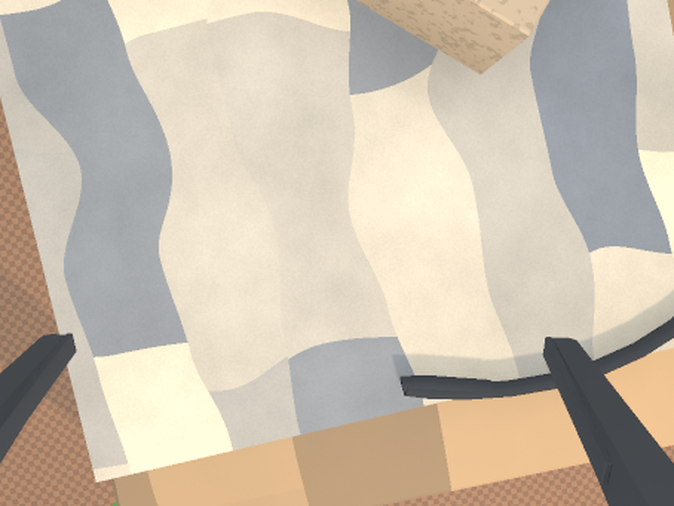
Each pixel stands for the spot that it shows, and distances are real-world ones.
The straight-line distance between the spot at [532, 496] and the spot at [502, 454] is 105.1cm.
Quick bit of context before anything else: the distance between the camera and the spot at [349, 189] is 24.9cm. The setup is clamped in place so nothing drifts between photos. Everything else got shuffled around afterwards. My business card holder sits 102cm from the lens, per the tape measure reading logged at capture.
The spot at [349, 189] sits 24.9cm from the camera.
